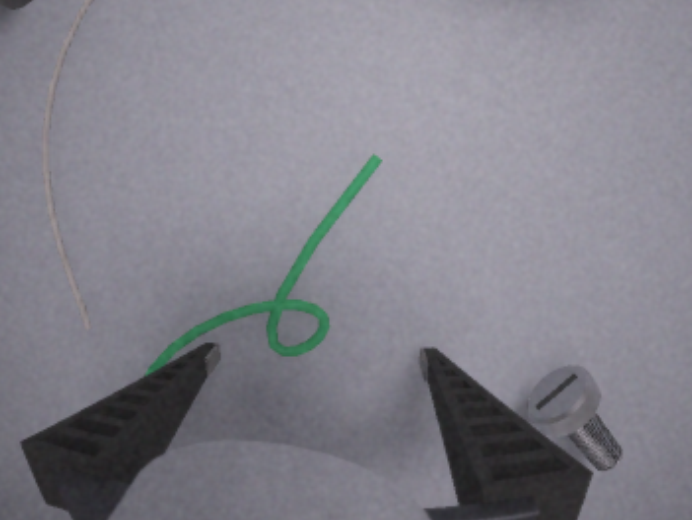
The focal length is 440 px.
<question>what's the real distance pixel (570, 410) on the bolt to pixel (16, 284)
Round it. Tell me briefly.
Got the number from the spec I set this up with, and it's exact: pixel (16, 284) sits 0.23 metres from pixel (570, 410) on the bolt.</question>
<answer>I'll go with the given 0.23 metres.</answer>
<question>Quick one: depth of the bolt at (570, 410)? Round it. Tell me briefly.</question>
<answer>0.14 metres.</answer>
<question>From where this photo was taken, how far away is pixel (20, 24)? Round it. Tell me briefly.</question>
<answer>0.13 metres.</answer>
